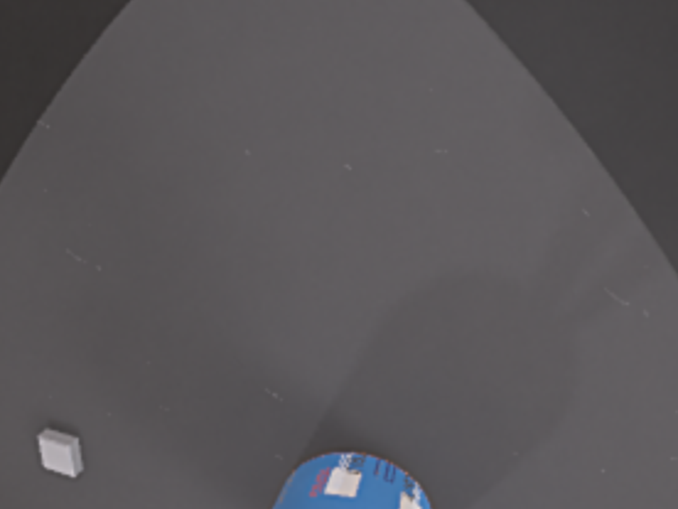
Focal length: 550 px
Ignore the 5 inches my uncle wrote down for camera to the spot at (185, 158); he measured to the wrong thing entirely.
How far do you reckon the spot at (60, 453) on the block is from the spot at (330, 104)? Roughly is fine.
9 inches

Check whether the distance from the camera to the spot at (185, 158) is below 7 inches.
no

